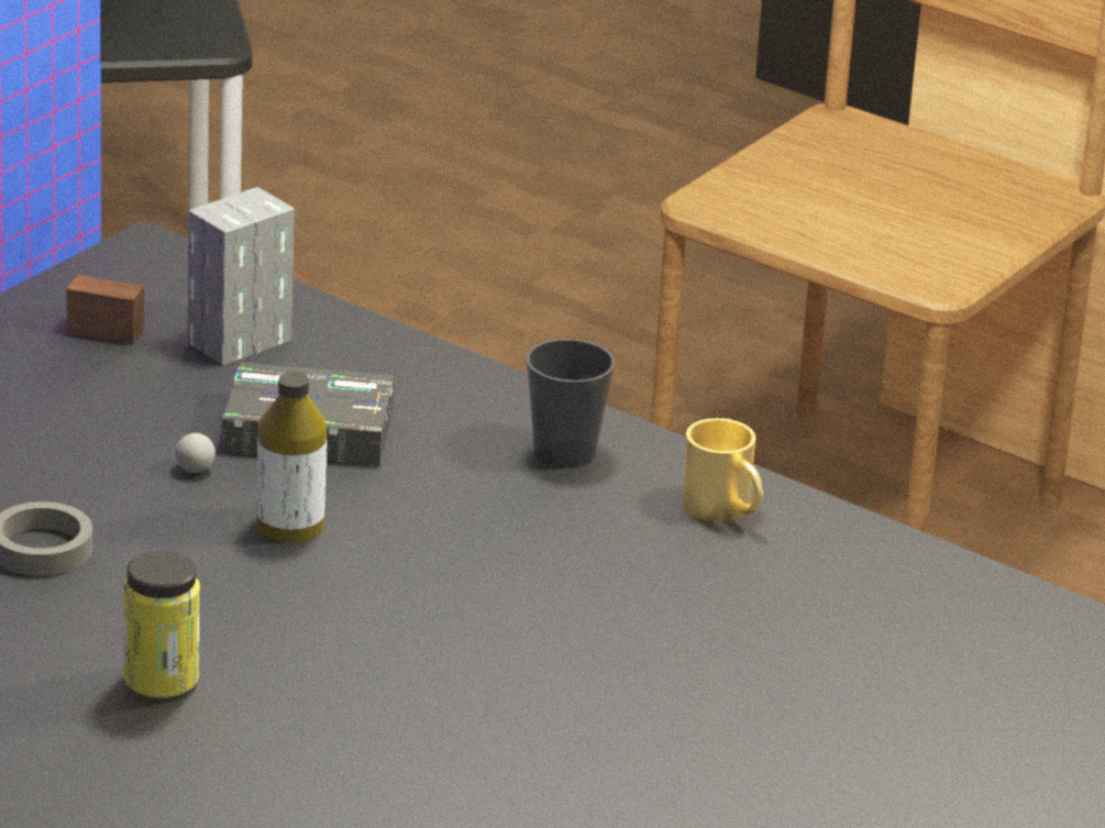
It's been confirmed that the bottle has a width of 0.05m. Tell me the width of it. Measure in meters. 0.05m
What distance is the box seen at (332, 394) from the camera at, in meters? roughly 3.29m
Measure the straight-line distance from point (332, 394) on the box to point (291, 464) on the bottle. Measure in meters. roughly 0.18m
